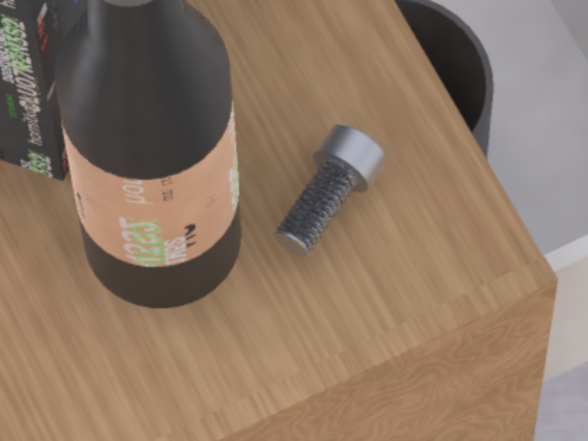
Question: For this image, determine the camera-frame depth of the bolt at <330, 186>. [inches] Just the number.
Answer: 48.2

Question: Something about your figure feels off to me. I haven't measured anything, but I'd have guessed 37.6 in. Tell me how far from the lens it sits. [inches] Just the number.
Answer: 48.2

